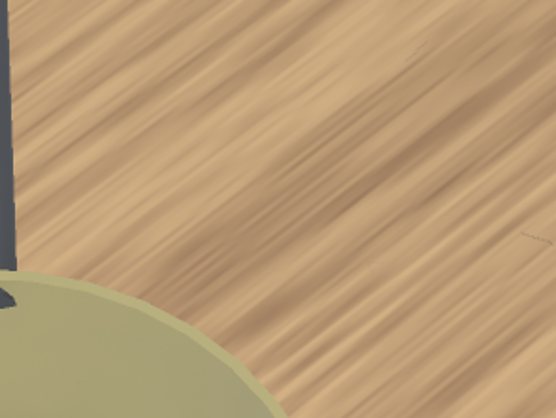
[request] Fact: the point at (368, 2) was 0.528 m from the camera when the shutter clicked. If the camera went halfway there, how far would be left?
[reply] It works out to 0.264 m.
